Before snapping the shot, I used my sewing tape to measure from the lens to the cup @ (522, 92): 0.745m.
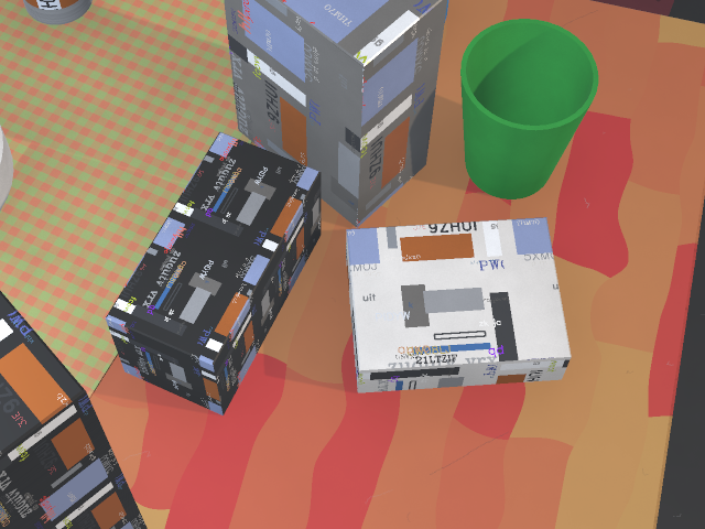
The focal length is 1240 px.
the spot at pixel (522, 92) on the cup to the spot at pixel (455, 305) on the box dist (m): 0.149
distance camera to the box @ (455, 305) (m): 0.68
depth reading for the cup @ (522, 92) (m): 0.745
